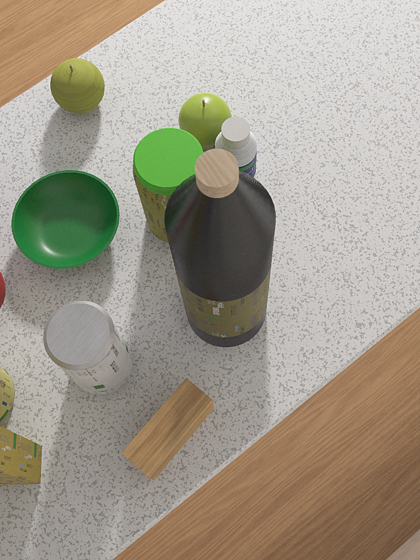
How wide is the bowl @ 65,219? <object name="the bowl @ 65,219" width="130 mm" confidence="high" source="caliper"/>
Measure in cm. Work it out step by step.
Actual span: about 13.0 cm (given)
There's nothing to calculate: the width is 13.0 cm.
